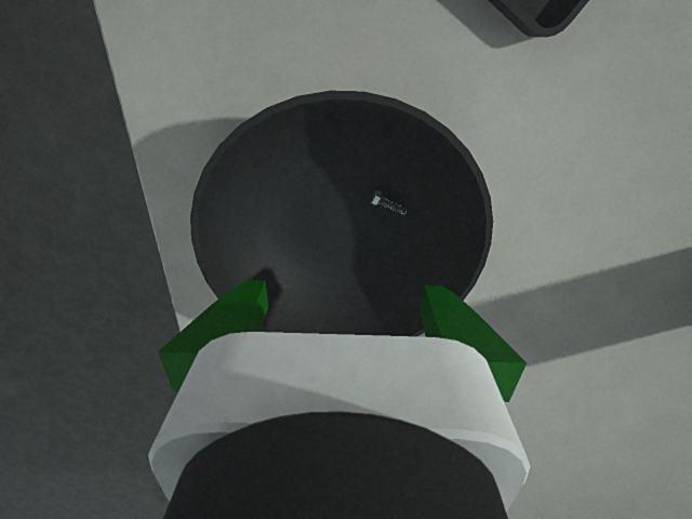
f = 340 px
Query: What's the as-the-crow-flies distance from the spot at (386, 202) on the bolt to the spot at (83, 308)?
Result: approximately 1482mm
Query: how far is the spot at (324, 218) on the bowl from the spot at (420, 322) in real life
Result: approximately 82mm
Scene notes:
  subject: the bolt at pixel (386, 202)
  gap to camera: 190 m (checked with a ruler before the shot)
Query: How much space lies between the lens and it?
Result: About 187mm, going by the photo. Is 190 m a typo?
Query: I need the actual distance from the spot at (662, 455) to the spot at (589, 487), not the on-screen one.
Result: approximately 85mm
